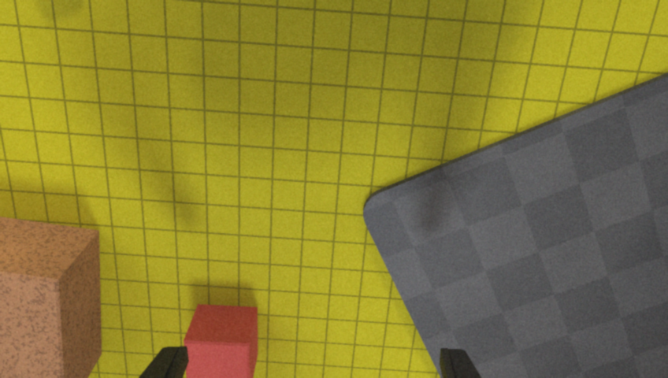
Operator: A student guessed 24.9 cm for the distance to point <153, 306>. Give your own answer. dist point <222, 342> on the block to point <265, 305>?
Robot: 2.5 cm
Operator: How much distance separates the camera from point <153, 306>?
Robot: 21.5 cm
